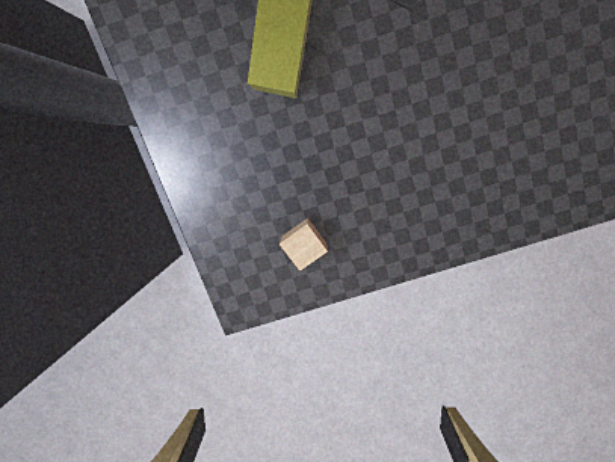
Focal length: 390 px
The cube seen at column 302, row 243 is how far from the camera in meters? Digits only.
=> 0.427
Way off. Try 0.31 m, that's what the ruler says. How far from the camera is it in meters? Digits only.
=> 0.31
